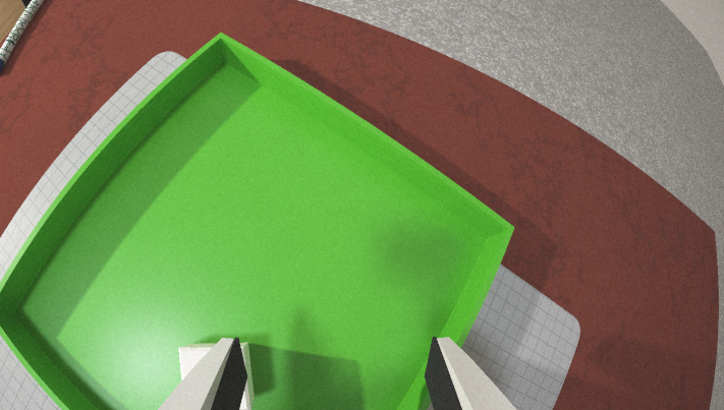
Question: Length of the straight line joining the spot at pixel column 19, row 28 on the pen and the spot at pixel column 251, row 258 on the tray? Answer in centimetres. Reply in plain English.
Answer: Somewhere around 25.6 centimeters.

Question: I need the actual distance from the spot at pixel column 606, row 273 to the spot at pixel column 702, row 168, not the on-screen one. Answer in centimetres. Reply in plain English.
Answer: Estimated: 247.5 centimeters.

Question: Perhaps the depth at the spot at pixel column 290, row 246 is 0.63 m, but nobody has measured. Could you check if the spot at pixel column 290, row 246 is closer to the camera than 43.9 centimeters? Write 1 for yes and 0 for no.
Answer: 1

